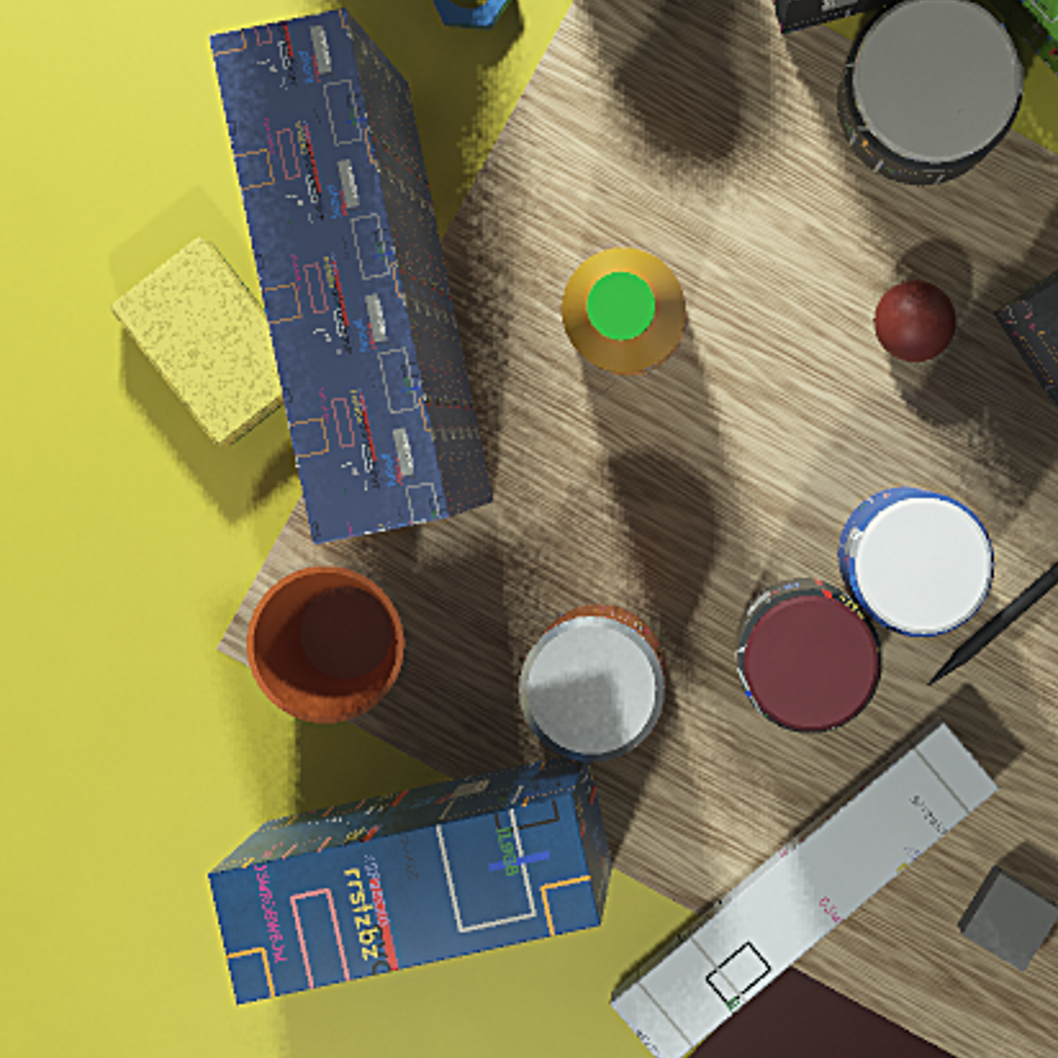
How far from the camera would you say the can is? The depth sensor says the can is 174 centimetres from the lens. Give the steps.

Distance ≈ 174.0 cm (your figure)
There's nothing to calculate: the depth is 174.0 cm.
